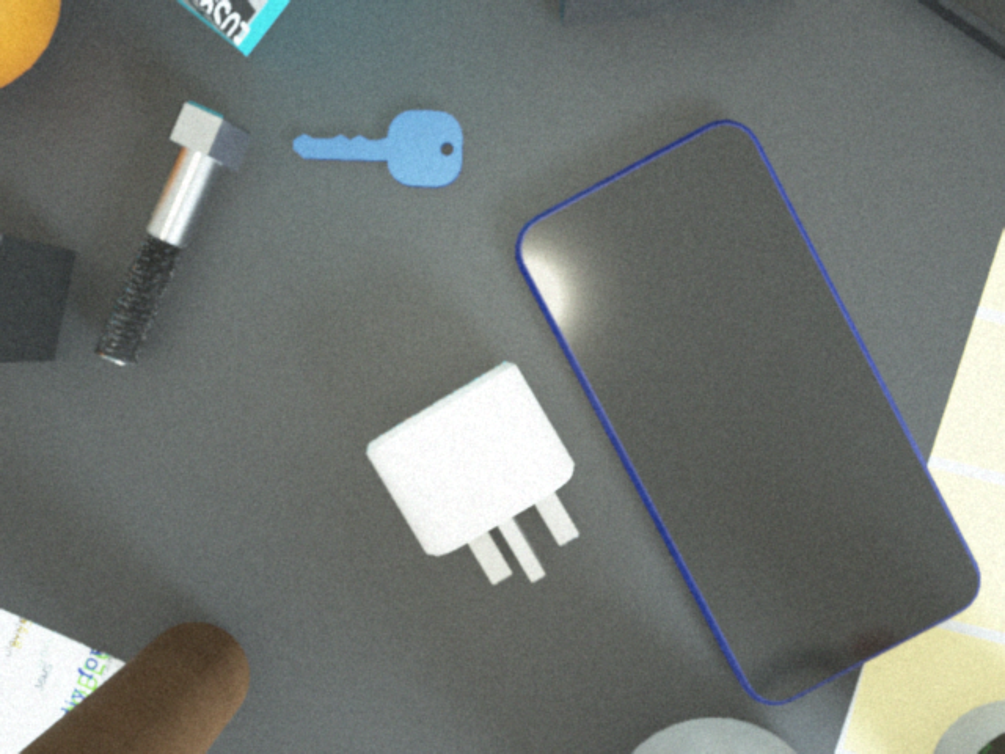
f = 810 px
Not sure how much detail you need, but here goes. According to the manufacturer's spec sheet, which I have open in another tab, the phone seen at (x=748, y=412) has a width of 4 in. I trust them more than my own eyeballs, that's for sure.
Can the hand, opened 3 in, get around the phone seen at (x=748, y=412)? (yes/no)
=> no
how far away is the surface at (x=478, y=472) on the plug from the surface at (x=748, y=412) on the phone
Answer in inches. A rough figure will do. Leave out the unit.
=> 4
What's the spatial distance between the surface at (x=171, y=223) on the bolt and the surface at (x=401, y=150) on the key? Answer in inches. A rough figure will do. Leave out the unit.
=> 3
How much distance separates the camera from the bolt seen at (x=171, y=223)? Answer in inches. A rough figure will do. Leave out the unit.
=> 12
